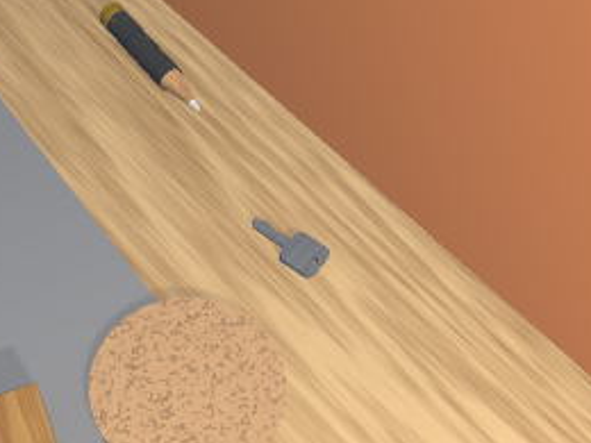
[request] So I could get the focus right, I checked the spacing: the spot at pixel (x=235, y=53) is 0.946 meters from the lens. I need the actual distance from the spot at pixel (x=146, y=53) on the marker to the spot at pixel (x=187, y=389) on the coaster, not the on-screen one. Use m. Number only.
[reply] 0.23
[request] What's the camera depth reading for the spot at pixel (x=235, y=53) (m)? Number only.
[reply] 0.946
